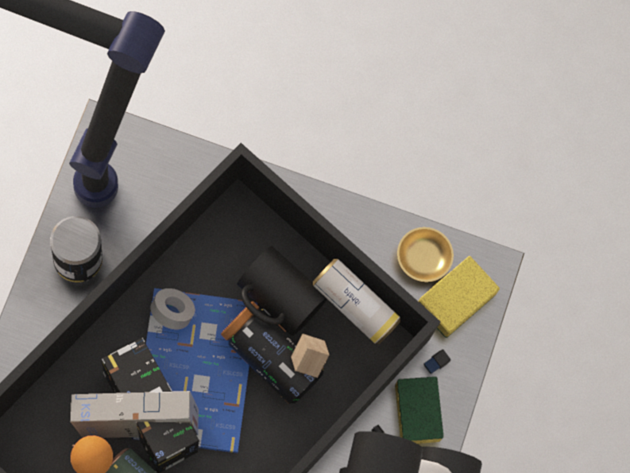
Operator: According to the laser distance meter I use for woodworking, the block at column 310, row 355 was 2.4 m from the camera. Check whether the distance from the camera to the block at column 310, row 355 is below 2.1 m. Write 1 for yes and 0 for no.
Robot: 0
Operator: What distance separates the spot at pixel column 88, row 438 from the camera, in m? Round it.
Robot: 2.4
